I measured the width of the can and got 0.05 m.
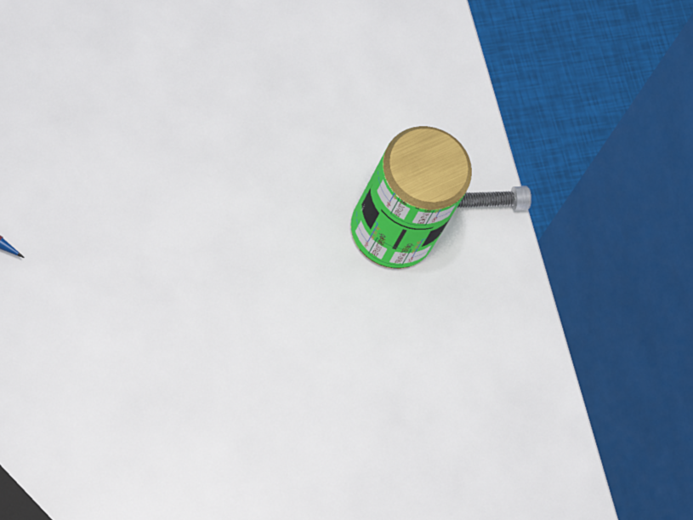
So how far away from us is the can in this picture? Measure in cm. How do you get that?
Actual size = 5.0 cm (your figure)
Opposite edges: (372, 176), (449, 218)
Size in the image = √((449 − 372)² + (218 − 176)²) = 88 px
Focal length ≈ 3100 px
Depth = focal length × actual size ÷ size in the image = 3100 × 5.0 ÷ 88 = 176.1 cm
